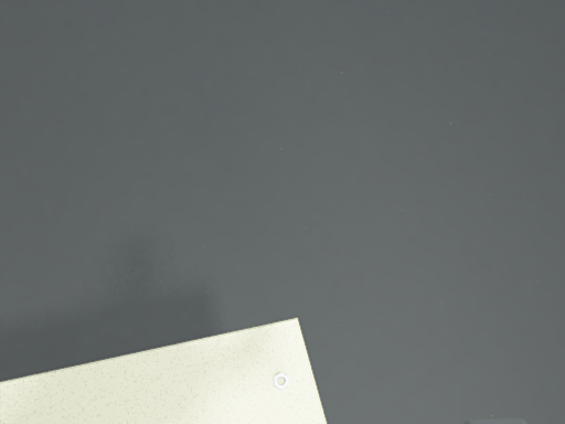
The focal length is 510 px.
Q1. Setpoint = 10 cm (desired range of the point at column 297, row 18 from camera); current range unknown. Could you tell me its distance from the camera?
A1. 198.9 cm

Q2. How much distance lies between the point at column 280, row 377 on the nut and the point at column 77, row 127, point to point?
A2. 146.7 cm

